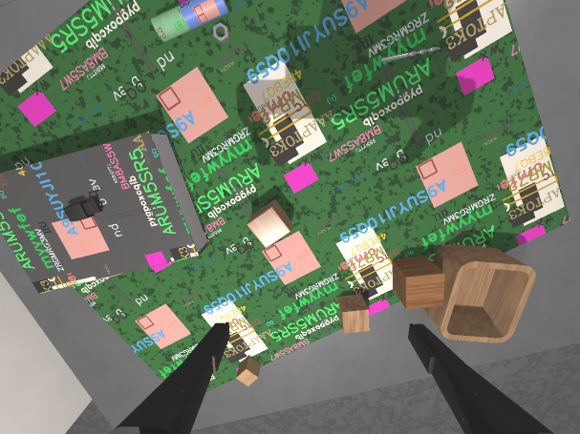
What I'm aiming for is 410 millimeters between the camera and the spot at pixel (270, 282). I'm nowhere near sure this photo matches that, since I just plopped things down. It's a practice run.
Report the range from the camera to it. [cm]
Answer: Maybe 30.5 cm.
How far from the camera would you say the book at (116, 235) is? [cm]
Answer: 25.4 cm or so.
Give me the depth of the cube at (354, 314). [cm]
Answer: Approximately 28 cm.
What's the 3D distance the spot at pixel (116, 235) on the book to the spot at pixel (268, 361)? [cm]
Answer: 24.6 cm
